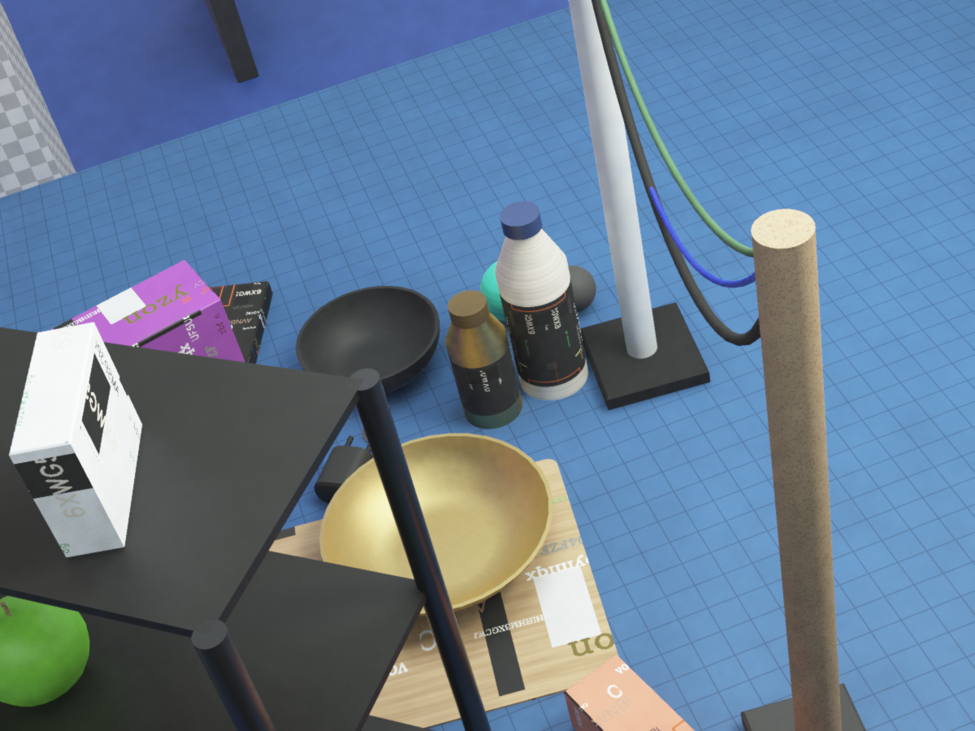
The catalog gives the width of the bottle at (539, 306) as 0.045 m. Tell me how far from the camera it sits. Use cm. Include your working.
Real size = 4.5 cm (as stated)
Edge pixels: (503, 307), (572, 293)
Size in pixels = sqrt((572 - 503)**2 + (307 - 293)**2) = 70 px
Focal length ~ 1550 px
Depth = focal length * real size / size in pixels = 1550 * 4.5 / 70 = 99.6 cm
